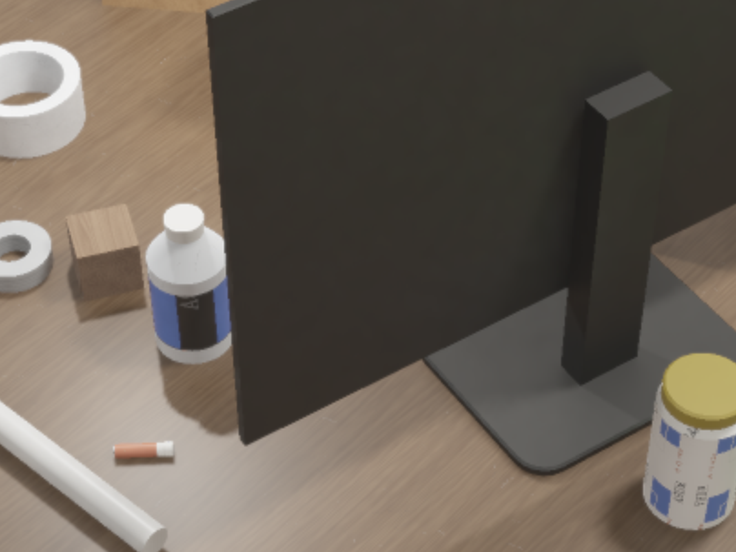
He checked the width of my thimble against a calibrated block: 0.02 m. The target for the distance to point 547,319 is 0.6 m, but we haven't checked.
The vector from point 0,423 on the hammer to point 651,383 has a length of 0.49 m.
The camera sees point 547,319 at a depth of 1.57 m.
